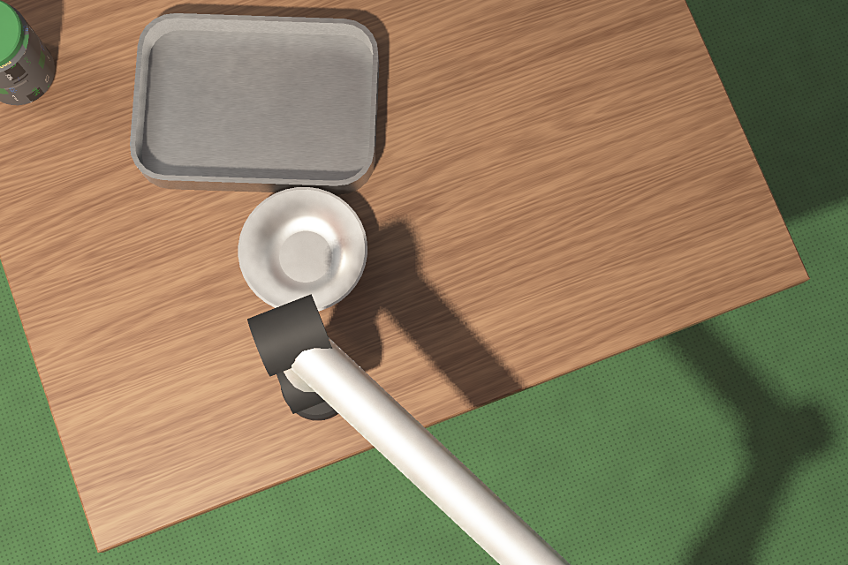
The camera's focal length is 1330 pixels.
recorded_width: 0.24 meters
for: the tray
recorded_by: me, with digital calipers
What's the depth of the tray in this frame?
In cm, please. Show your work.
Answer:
Real size ≈ 24.0 cm (from the question)
Edge pixels: (134, 99), (377, 107)
Size in pixels = sqrt((377 - 134)^2 + (107 - 99)^2) = 243 px
Distance from the camera = focal length * real size / size in pixels = 1330 * 24.0 / 243 = 131.4 cm
